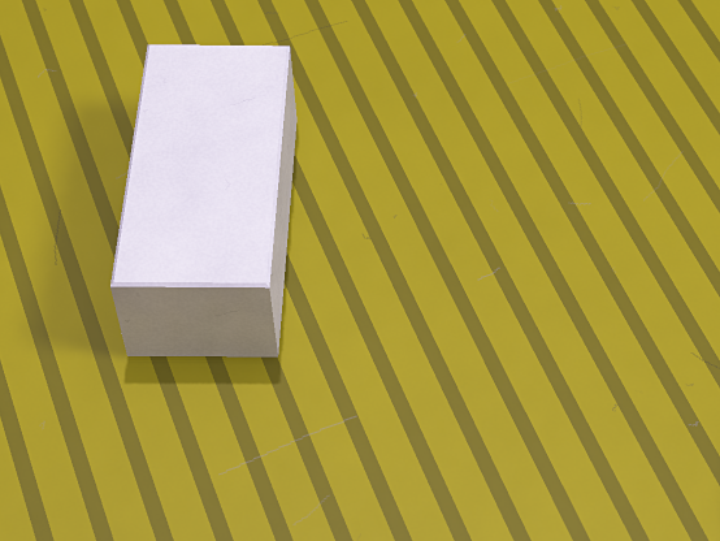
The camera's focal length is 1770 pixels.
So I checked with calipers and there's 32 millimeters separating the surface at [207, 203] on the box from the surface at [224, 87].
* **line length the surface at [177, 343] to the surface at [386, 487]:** 53 millimeters
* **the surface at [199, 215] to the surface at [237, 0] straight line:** 91 millimeters
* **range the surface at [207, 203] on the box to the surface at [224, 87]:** 32 millimeters
